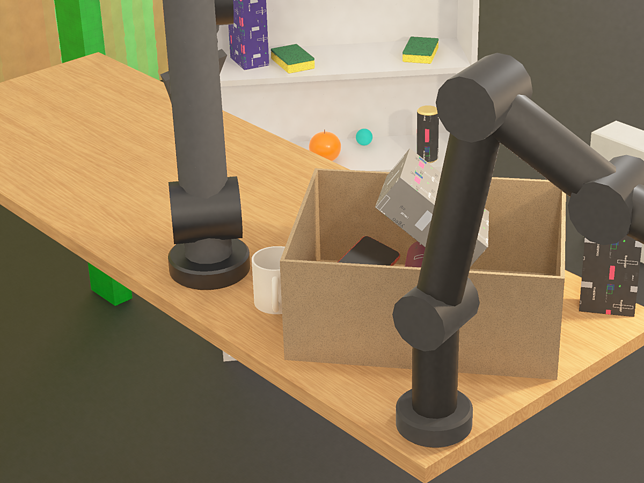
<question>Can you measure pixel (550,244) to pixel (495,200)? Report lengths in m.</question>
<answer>0.12 meters</answer>
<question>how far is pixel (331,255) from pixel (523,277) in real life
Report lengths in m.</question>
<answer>0.46 meters</answer>
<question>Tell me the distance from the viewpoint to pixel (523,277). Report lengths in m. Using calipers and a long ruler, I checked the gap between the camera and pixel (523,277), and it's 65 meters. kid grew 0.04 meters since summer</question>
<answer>That 65 meters doesn't fit this picture. I'd estimate 1.86 meters.</answer>
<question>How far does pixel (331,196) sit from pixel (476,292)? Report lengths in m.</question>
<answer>0.49 meters</answer>
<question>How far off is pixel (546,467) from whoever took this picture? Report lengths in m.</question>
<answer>3.08 meters</answer>
